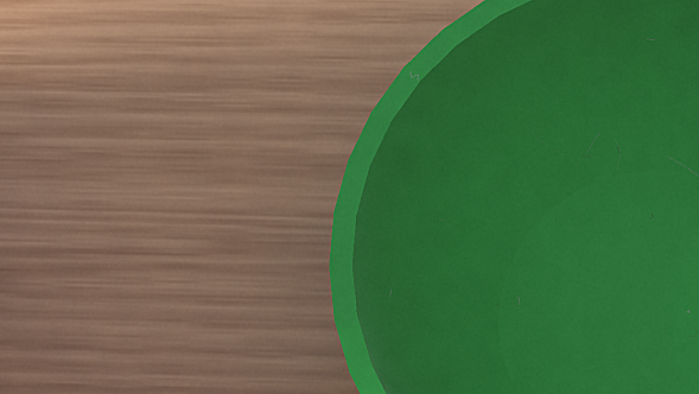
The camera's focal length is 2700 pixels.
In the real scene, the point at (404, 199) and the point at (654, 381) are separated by 4.2 cm, point to point.
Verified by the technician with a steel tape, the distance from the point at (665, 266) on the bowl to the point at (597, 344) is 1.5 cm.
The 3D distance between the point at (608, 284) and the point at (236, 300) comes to 5.3 cm.
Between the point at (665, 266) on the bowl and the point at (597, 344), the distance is 1.5 cm.
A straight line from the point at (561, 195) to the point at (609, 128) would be 1.2 cm long.
